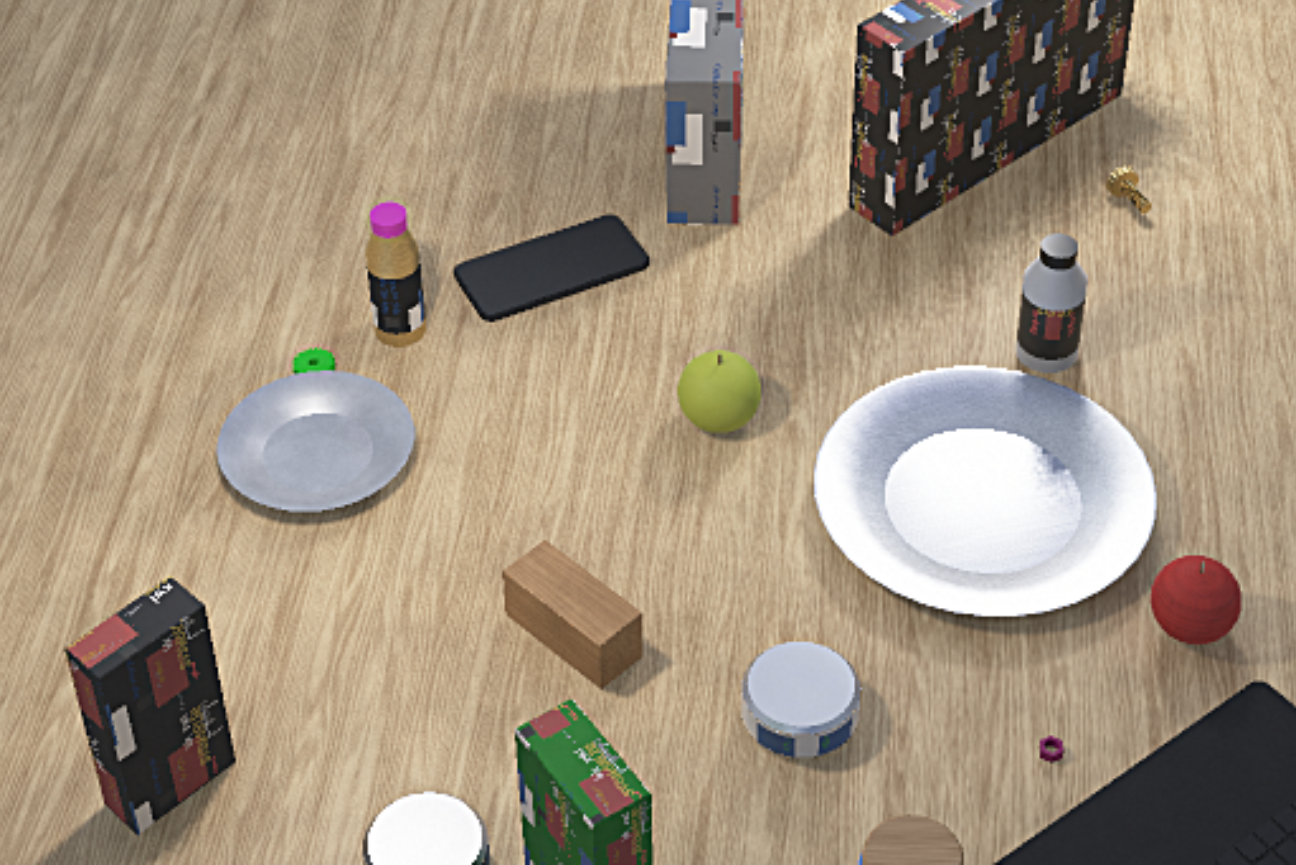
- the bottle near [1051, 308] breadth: 0.05 m
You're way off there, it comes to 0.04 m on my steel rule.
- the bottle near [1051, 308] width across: 0.04 m
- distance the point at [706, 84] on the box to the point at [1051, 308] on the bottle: 0.28 m
